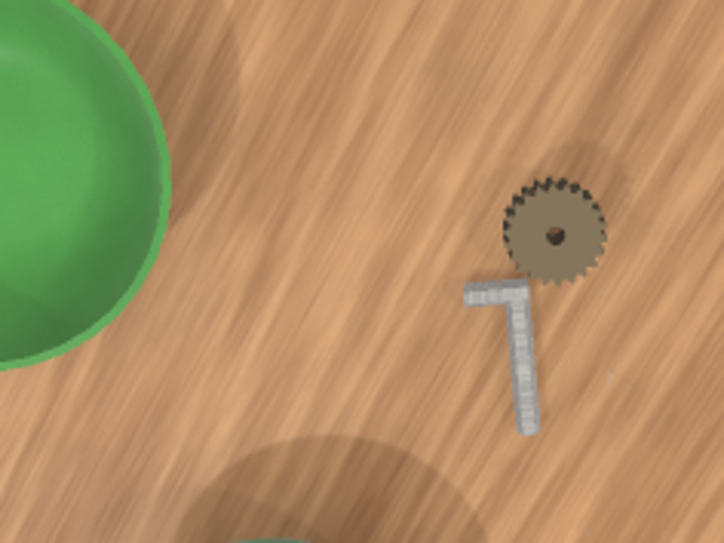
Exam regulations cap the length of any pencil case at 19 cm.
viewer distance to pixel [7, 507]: 41 cm
